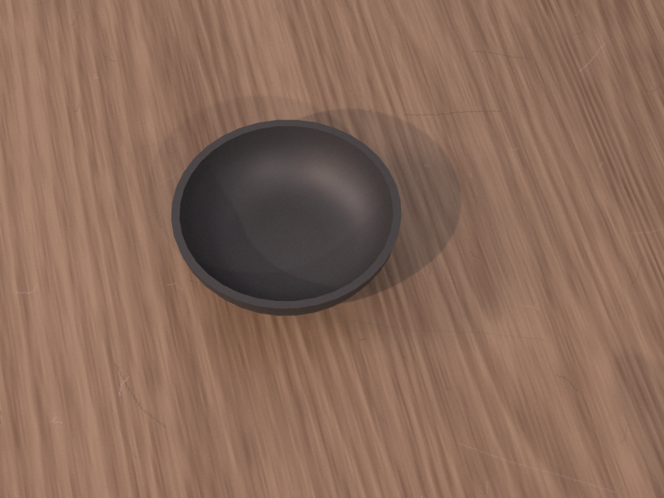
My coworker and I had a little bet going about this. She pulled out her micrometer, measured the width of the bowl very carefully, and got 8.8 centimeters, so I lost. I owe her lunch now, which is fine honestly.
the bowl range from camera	63.1 centimeters.
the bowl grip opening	8.8 centimeters.
